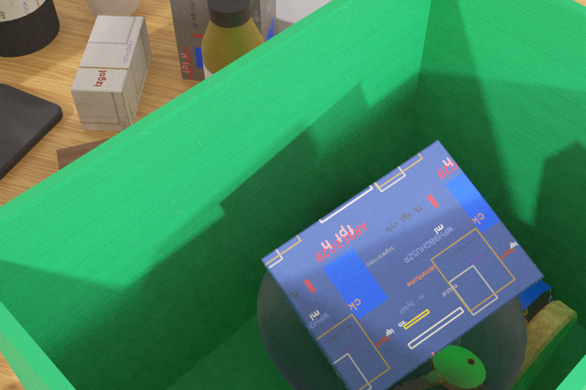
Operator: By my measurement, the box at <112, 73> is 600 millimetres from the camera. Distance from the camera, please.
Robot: 600 millimetres
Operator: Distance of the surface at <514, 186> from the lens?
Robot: 473 millimetres
